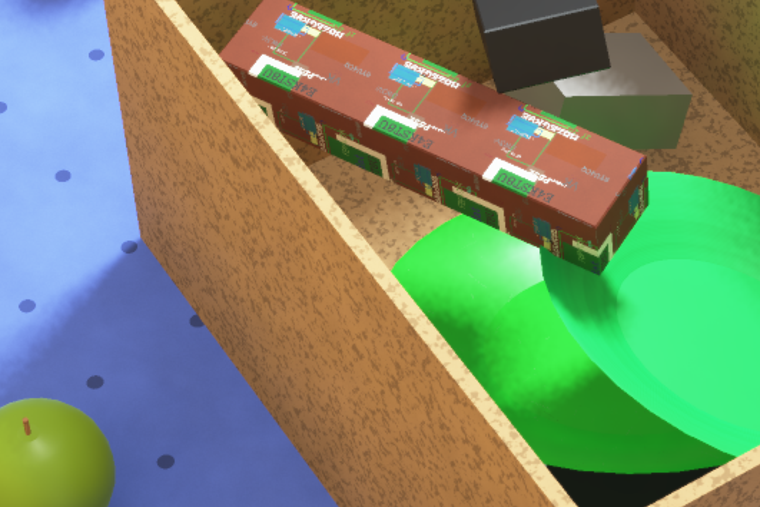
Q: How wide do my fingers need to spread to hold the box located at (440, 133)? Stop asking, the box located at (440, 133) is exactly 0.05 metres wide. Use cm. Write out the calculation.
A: Physical span = 5.0 cm (from the question)
No estimate is needed, so the answer is 5.0 cm.
